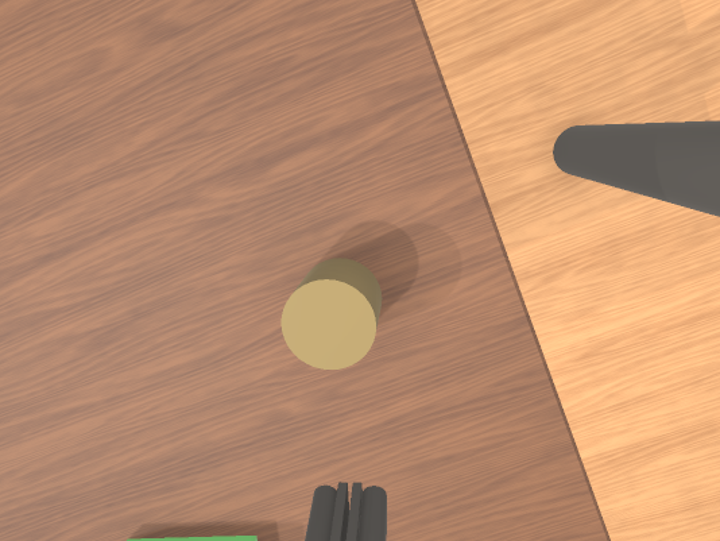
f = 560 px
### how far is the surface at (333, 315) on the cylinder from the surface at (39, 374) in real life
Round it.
19 centimetres

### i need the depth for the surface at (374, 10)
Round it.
26 centimetres

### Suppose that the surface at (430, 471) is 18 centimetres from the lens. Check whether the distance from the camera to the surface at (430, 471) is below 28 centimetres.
yes

